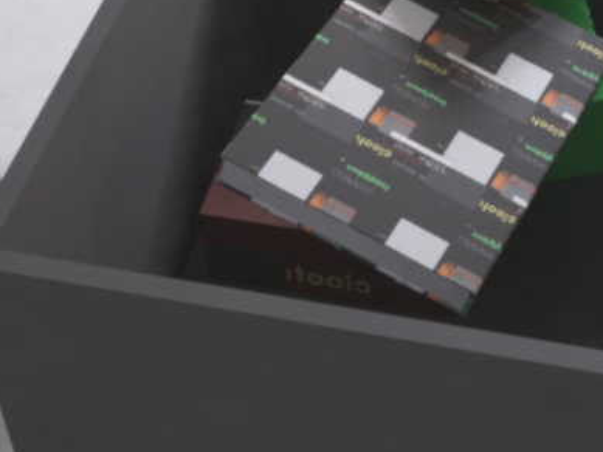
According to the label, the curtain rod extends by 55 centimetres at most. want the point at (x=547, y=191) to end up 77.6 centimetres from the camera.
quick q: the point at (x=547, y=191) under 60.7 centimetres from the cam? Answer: no
